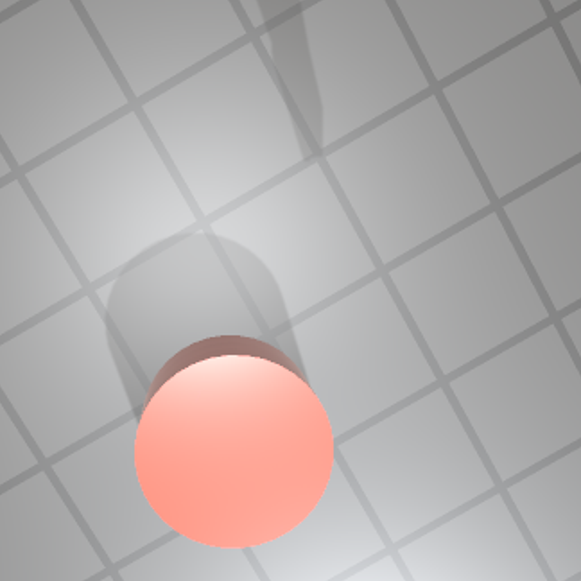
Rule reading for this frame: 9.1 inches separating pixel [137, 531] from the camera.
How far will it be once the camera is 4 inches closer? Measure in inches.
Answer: 5.1
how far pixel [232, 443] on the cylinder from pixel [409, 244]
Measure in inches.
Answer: 2.9
